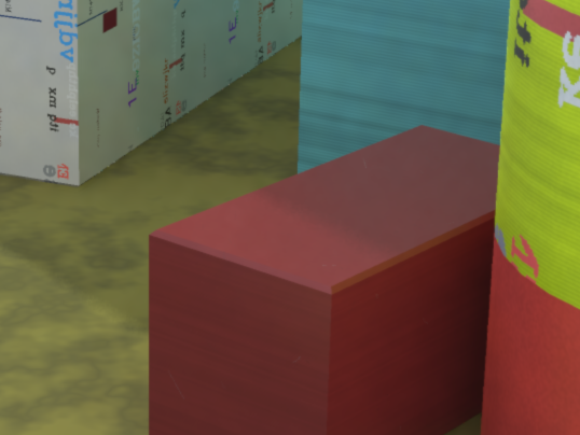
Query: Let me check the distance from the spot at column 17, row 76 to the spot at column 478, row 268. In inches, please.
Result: about 5.7 inches
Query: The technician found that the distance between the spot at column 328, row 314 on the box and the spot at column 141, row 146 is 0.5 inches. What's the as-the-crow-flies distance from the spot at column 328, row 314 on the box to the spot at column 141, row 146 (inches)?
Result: That 0.5 inches doesn't fit this picture. I'd estimate 6.9 inches.
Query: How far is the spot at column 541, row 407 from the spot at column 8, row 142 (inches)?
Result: about 7.2 inches
